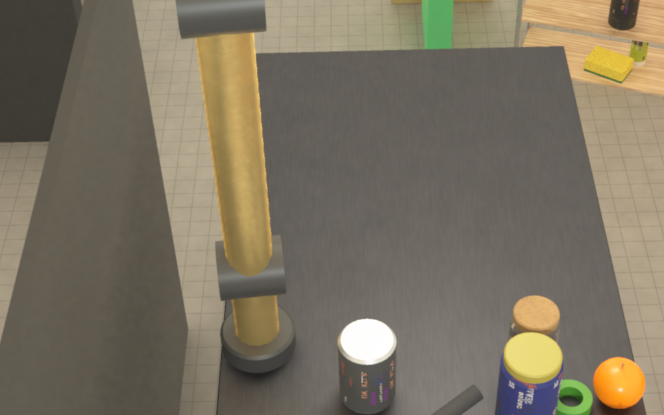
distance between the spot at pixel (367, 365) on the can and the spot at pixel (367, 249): 32 cm.
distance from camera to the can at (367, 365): 154 cm.
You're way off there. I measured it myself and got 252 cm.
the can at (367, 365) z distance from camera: 252 cm.
